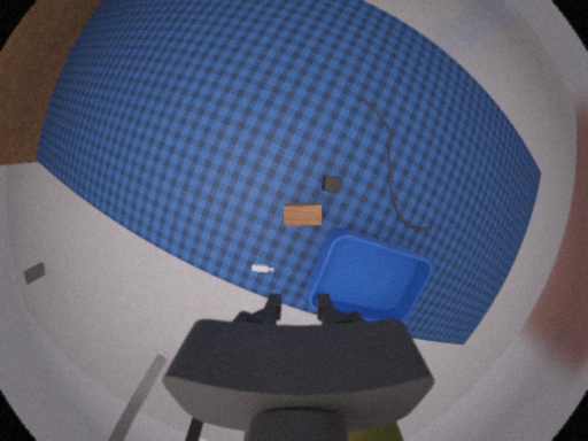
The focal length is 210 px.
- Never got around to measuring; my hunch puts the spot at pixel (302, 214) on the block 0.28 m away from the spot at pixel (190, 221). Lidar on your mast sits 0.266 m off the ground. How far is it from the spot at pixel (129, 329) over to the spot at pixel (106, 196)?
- 1.872 m
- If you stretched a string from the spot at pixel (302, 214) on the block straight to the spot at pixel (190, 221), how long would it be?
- 0.235 m
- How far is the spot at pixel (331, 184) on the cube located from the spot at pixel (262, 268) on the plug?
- 0.213 m
